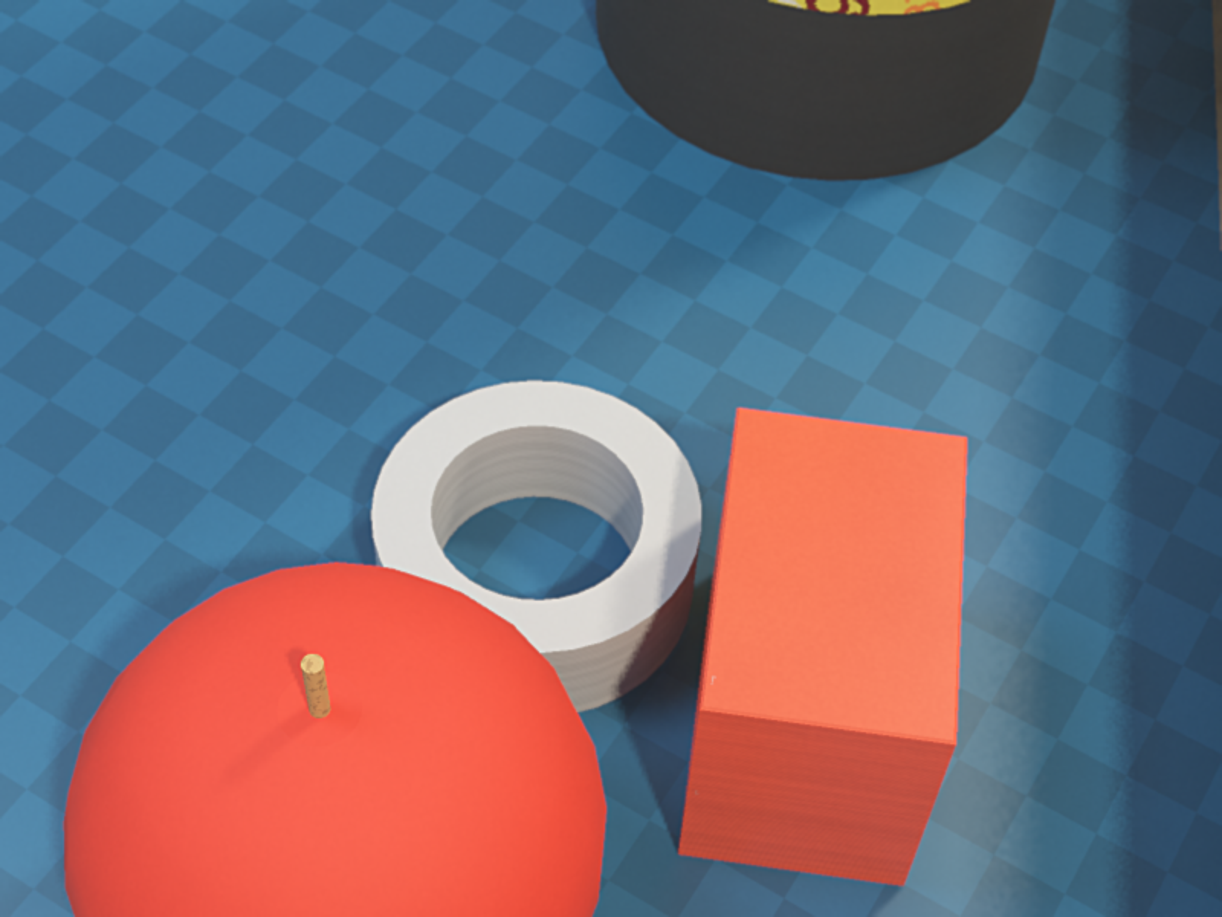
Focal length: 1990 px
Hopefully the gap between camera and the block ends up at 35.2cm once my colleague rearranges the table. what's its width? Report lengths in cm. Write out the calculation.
Depth ≈ 25.8 cm
Endpoints: (706, 632), (957, 664)
Size in pixels = √((957 - 706)² + (664 - 632)²) = 253 px
Actual size = depth · size in pixels / focal length = 25.8 · 253 / 1990 = 3.3 cm
